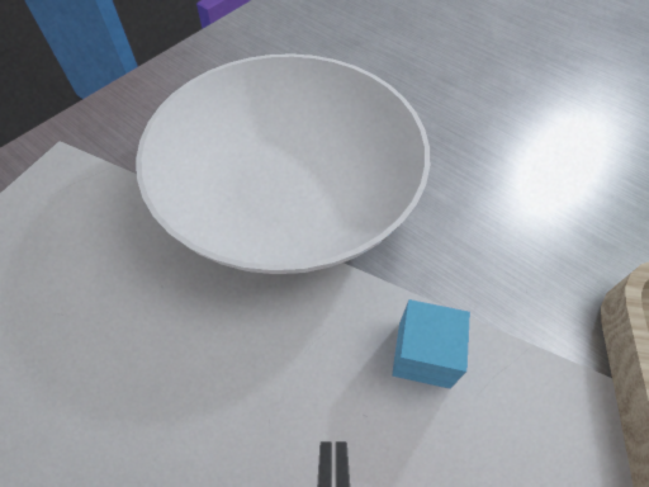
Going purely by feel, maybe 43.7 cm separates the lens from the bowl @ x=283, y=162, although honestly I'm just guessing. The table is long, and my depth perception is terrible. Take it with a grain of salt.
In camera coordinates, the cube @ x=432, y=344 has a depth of 21.7 cm.
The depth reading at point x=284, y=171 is 30.9 cm.
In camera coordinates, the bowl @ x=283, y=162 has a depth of 31.4 cm.
